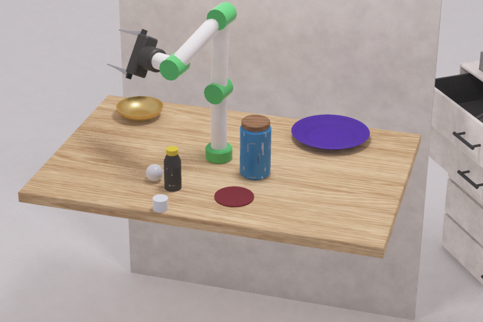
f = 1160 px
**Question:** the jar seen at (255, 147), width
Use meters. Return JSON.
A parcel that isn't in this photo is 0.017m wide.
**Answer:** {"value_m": 0.08}

